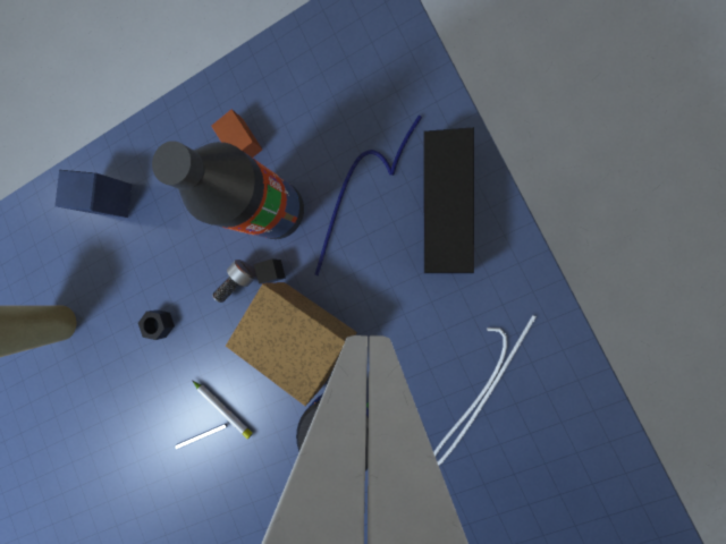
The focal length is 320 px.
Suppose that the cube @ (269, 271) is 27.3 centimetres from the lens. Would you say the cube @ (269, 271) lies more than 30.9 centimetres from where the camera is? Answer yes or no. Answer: No
